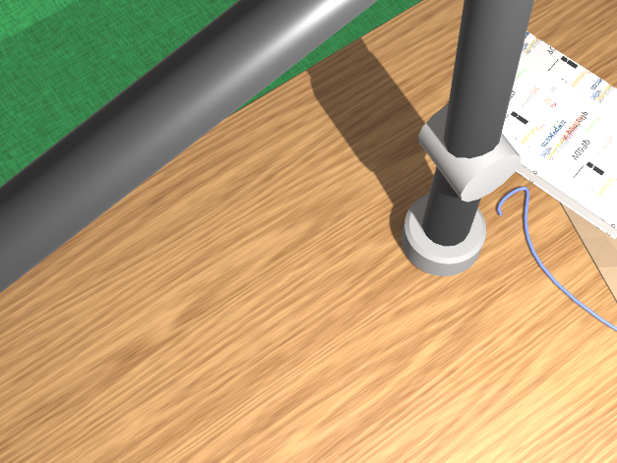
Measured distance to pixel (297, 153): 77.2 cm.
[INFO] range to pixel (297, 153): 77.2 cm.
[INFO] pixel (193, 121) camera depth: 40.3 cm.
